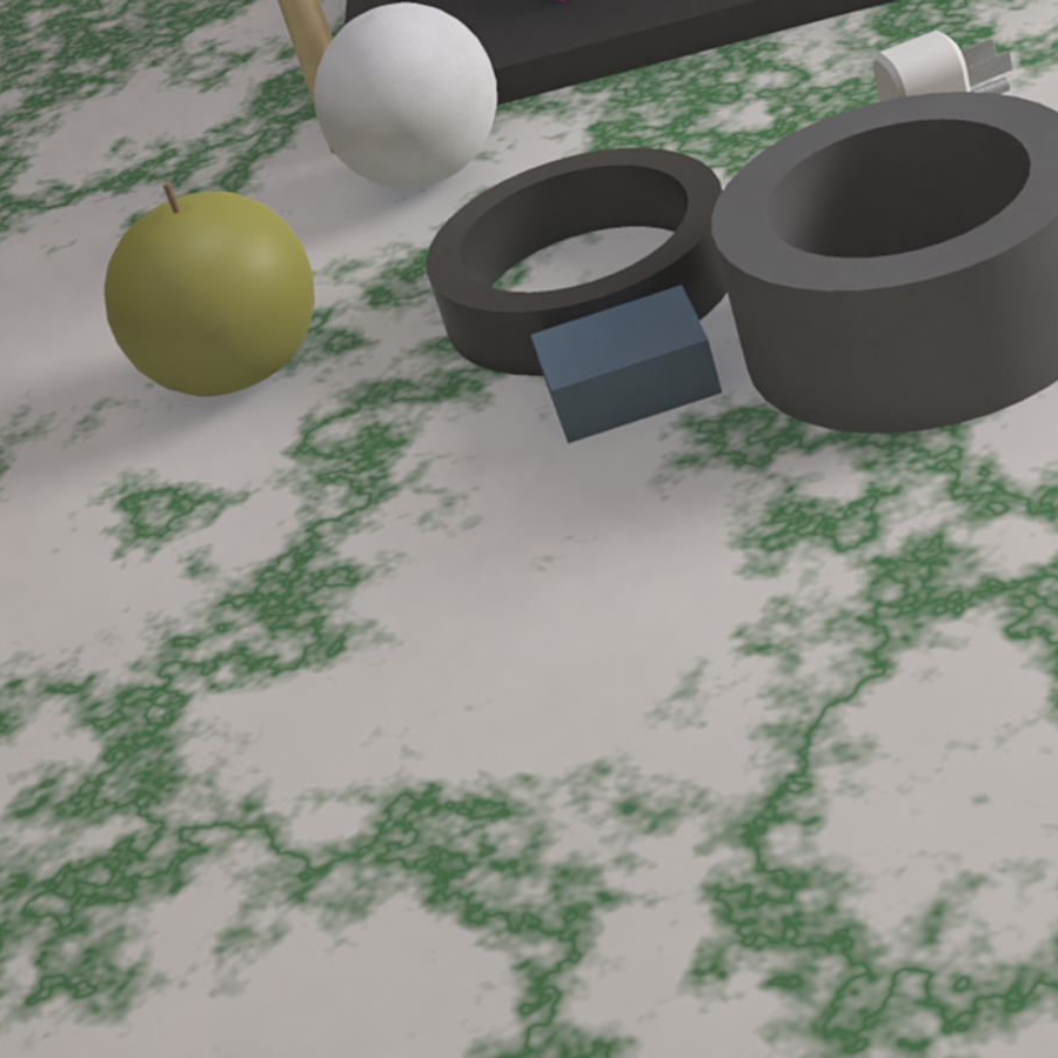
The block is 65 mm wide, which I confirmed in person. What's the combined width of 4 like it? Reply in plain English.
That would be 260 mm.

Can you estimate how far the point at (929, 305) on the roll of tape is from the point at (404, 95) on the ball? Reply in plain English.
The distance from the point at (404, 95) on the ball to the point at (929, 305) on the roll of tape is 339 mm.

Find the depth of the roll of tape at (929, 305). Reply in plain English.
The roll of tape at (929, 305) has a depth from the camera of 893 mm.

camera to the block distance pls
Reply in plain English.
Along the camera's viewing axis, the block is 970 mm out.

